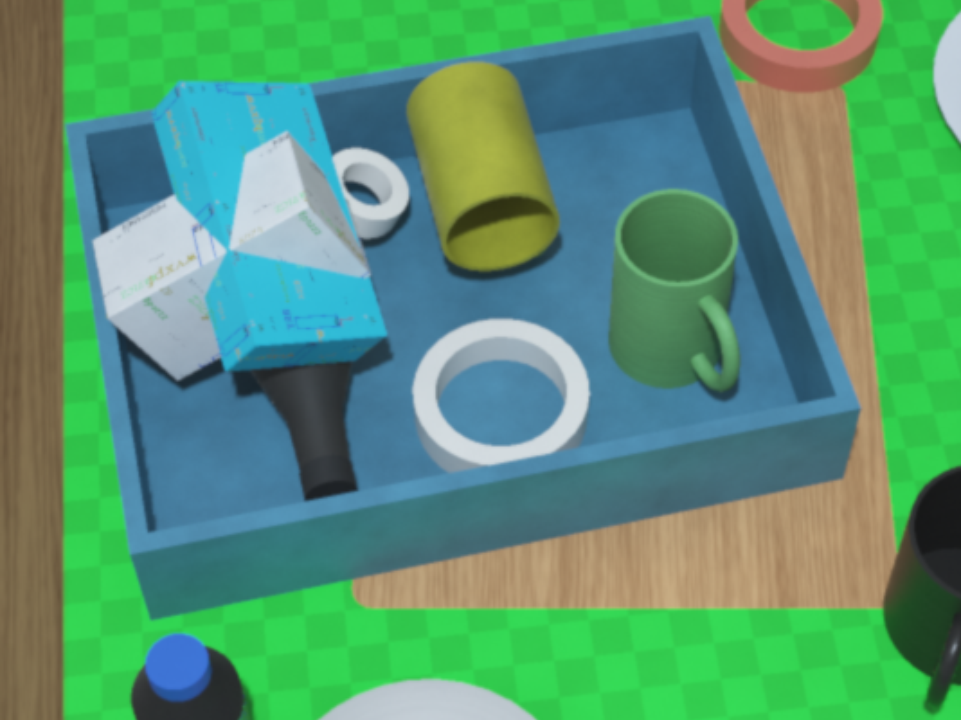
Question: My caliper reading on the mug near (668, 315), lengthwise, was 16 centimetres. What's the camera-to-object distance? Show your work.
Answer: True size ≈ 16.0 cm (as stated)
Endpoints: (673, 189), (673, 387)
Apparent size = 387 - 189 = 198 px
Focal length ≈ 2100 px
Depth = focal length × true size / apparent size = 2100 × 16.0 / 198 = 169.7 cm
